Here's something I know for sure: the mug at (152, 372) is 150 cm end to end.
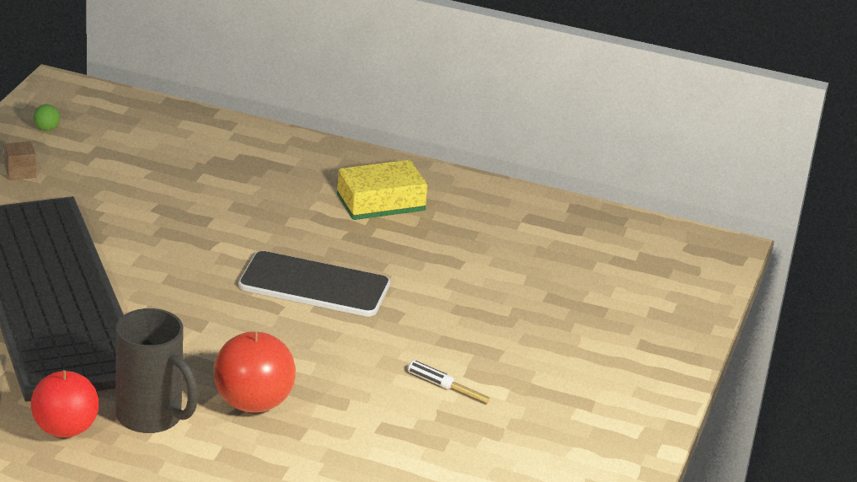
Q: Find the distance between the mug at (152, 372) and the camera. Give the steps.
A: 150 cm can't be right, so I'll go by the picture.
Actual size: about 12.3 cm
Opposite edges: (157, 308), (157, 431)
Apparent size = 431 - 308 = 123 px
Focal length: about 2140 px
Depth = focal length * actual size / apparent size = 2140 * 12.3 / 123 = 214.0 cm
